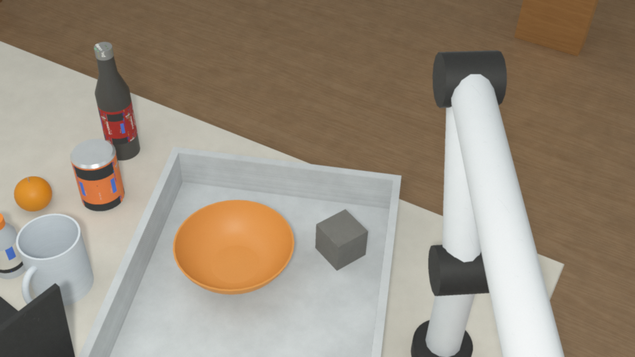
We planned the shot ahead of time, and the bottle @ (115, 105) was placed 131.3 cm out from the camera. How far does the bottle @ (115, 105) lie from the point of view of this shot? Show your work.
Depth ≈ 131.3 cm, as given
No estimate is needed, so the answer is 131.3 cm.
